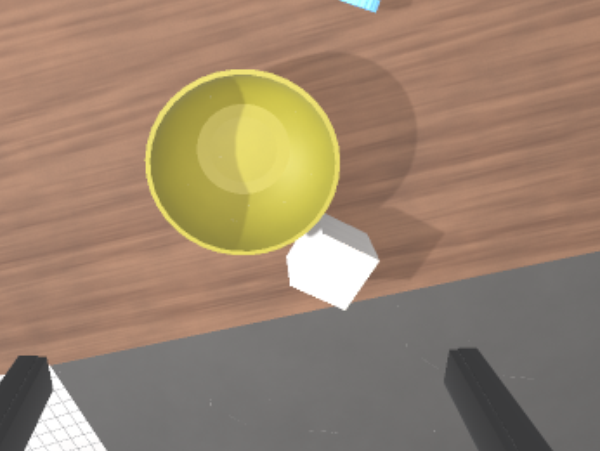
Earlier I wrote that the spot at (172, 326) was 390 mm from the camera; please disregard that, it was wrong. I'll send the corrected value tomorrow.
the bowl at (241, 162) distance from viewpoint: 355 mm.
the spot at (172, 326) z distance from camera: 411 mm.
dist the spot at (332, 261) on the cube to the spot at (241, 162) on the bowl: 90 mm.
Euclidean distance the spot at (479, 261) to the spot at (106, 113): 289 mm.
